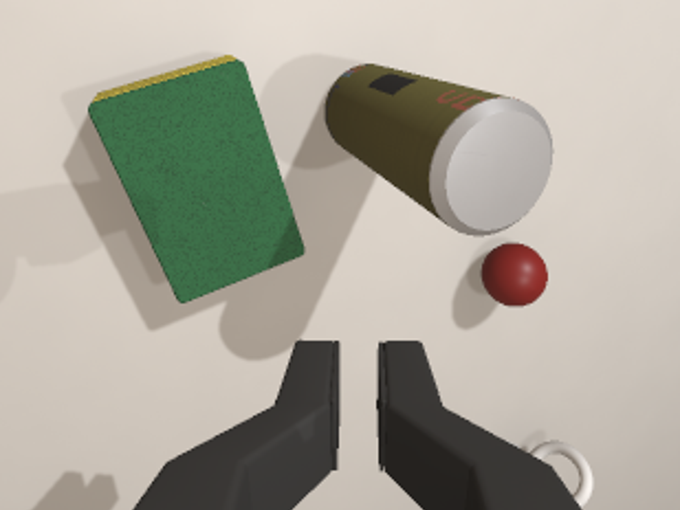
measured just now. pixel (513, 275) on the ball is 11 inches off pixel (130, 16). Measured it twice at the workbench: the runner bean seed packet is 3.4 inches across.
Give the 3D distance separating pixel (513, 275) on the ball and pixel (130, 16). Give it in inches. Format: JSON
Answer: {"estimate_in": 11}
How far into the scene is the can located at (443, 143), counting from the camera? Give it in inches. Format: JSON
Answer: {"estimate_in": 6.8}
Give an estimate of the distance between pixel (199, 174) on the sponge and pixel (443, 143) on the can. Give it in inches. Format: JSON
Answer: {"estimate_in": 5.1}
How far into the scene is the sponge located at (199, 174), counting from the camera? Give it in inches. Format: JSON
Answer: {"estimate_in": 9.8}
